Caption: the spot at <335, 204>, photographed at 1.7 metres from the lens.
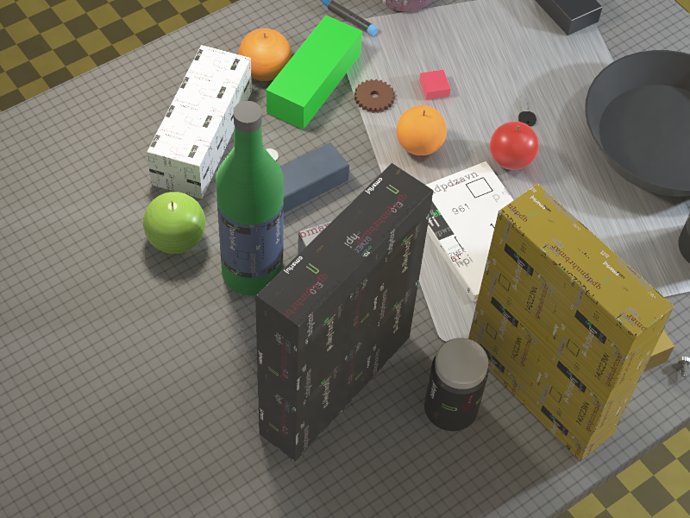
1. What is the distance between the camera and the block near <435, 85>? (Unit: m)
1.79 metres
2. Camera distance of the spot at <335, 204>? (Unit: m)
1.7 metres
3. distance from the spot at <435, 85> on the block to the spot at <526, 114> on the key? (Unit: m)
0.13 metres
